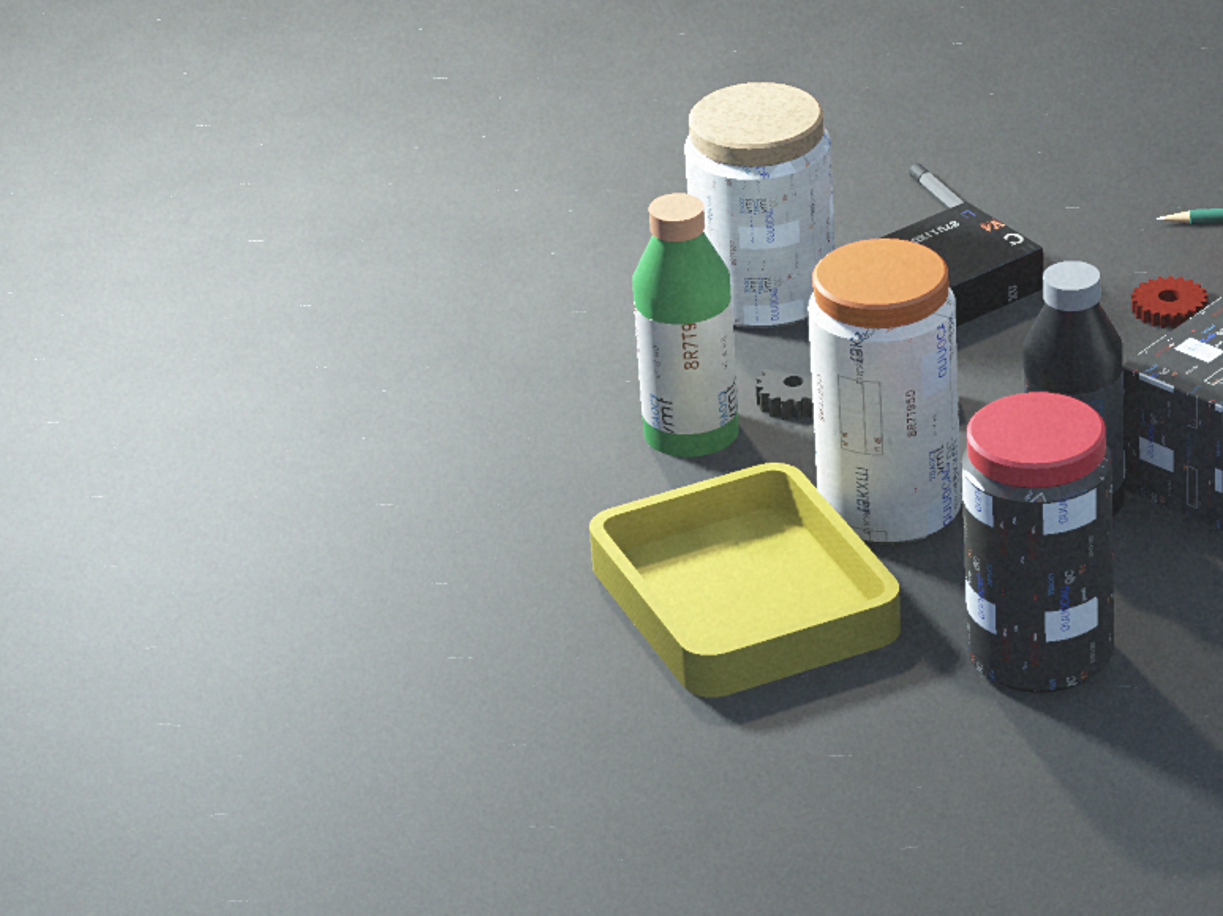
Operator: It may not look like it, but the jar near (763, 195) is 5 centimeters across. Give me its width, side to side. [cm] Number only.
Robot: 5
